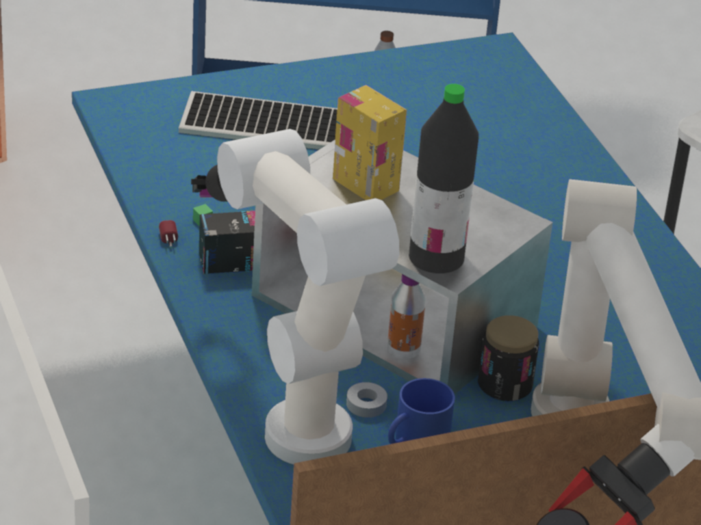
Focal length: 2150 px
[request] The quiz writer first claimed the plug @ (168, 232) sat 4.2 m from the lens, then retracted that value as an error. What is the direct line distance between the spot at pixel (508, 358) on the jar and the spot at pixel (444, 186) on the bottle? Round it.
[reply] 0.3 m
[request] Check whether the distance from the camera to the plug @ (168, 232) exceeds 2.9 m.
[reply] yes
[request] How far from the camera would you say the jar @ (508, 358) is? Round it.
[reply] 3.4 m
